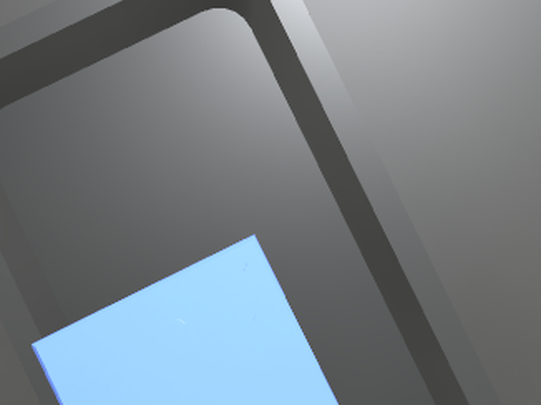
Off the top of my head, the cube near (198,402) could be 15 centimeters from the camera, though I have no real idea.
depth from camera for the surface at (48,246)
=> Roughly 17 centimeters.
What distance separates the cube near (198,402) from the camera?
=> Roughly 13 centimeters.
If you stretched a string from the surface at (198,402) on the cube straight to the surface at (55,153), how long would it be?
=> Roughly 8 centimeters.
